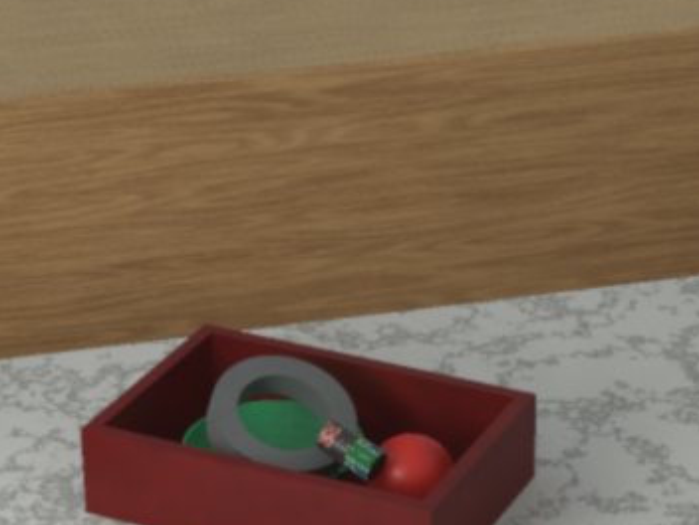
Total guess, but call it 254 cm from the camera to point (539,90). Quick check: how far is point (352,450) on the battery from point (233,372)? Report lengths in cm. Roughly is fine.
Around 13 cm

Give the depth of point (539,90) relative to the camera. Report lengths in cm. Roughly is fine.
Around 265 cm

